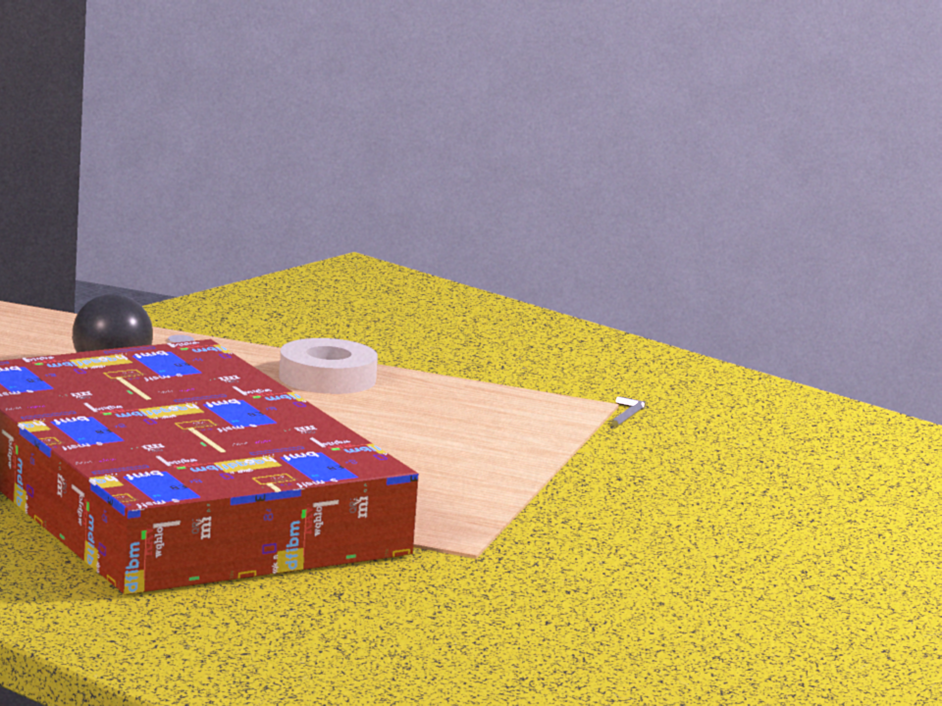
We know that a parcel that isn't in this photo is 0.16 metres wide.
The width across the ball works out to 0.05 metres.
